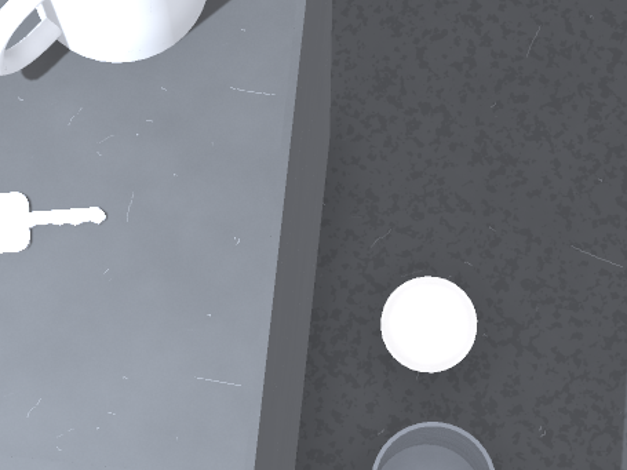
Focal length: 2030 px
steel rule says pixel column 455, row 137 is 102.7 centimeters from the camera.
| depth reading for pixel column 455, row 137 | 102.7 centimeters |
